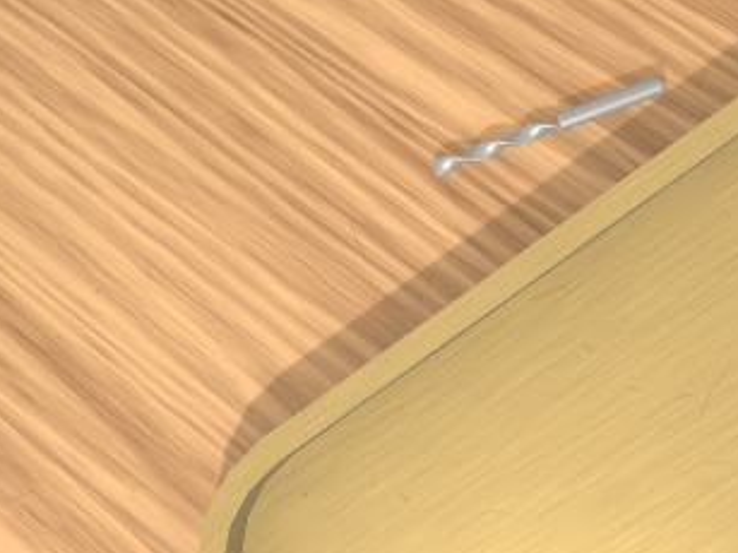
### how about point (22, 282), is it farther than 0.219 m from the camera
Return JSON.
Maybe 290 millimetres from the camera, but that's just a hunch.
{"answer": true}

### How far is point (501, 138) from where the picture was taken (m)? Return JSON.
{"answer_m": 0.259}

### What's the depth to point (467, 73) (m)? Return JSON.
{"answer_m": 0.262}

